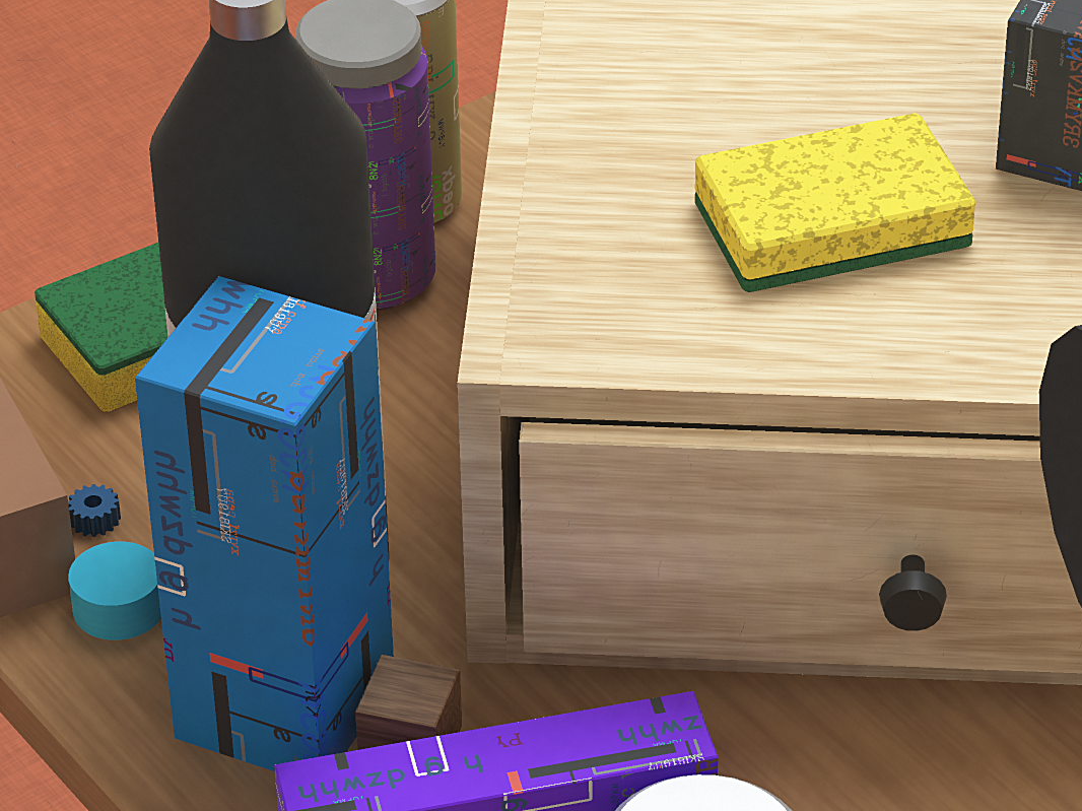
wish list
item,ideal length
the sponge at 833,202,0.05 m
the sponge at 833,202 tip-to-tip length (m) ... 0.11
